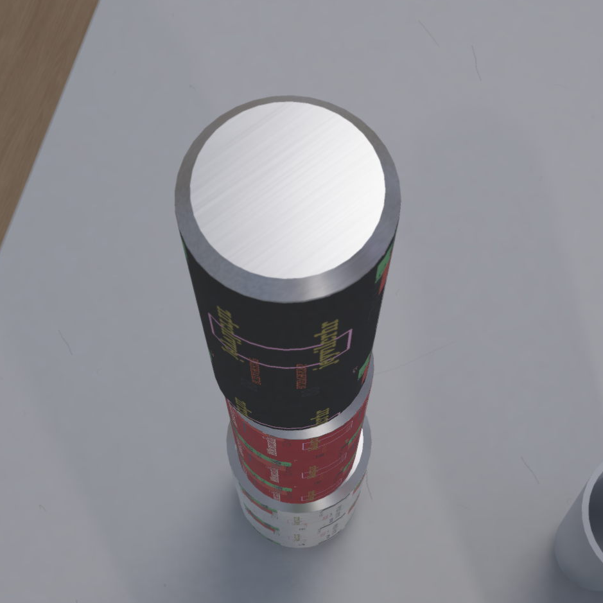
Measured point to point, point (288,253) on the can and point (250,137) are 3 cm apart.
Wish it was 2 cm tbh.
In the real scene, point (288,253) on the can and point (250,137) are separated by 3 cm, point to point.
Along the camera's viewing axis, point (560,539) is 60 cm out.
